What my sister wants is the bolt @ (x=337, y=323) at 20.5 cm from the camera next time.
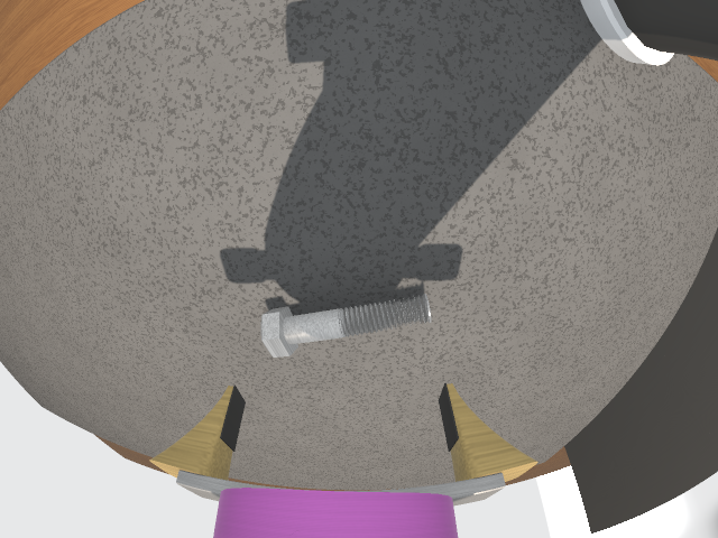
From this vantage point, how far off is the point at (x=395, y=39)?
~11.2 cm
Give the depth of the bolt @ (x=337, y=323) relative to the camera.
~18.3 cm
